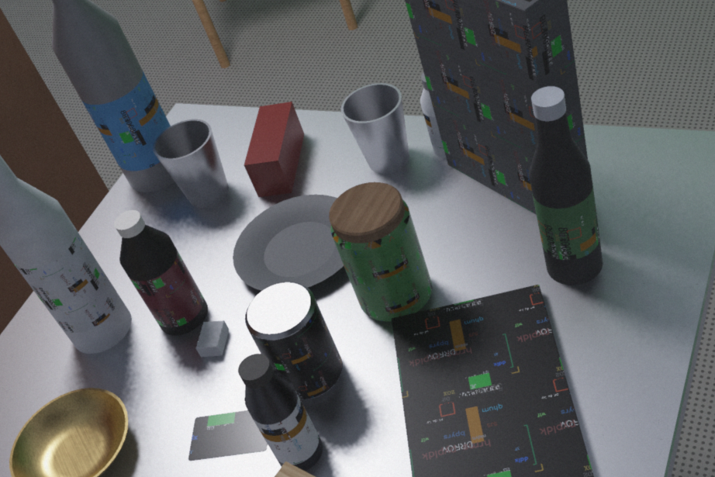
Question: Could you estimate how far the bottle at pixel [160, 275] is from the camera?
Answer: 1.077 meters

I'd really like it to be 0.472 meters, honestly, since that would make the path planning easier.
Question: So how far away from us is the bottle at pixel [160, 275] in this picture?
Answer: 1.077 meters

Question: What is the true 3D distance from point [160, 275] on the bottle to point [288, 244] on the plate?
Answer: 0.182 meters

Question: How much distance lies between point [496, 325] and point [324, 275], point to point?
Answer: 0.22 meters

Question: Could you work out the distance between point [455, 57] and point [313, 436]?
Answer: 0.426 meters

